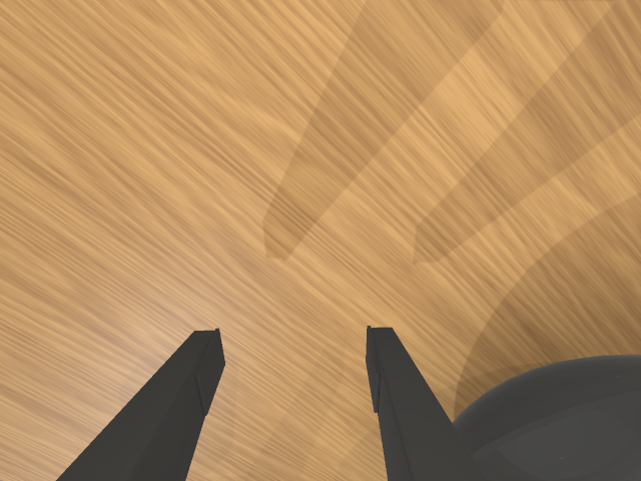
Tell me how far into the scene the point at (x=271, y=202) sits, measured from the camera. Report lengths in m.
0.11 m.
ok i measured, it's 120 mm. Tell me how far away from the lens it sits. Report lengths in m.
0.12 m.
